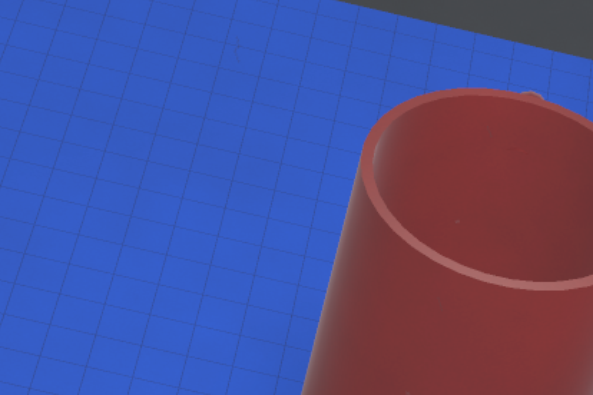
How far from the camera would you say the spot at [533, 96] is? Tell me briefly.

It's about 706 millimetres away.

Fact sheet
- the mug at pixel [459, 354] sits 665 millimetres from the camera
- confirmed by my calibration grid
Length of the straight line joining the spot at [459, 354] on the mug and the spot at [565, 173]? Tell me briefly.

Straight line: 71 millimetres.

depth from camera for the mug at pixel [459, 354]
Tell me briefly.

The answer is 665 millimetres.

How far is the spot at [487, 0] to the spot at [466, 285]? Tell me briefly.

477 millimetres

